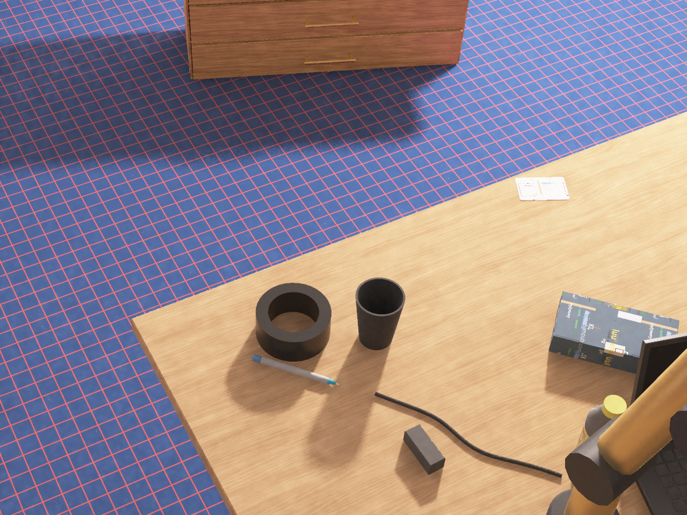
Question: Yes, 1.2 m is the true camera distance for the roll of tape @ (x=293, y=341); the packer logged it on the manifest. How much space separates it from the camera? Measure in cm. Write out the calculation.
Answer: Depth: about 120.0 cm (your figure)
So the depth is 120.0 cm.
